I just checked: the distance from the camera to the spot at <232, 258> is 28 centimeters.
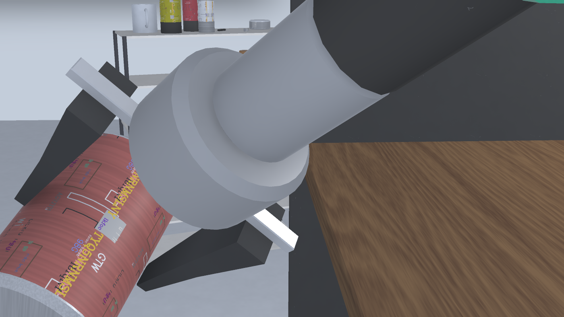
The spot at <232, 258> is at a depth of 28 centimeters.
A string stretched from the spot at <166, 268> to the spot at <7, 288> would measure 8 centimeters.
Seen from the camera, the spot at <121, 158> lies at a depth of 34 centimeters.
